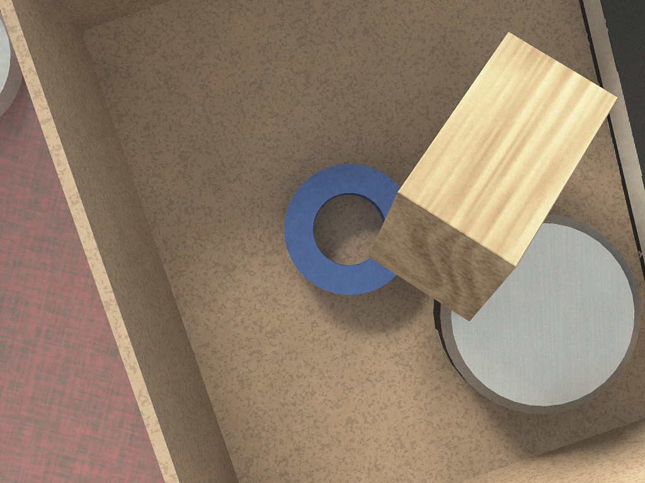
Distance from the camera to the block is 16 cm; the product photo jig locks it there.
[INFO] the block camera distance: 16 cm
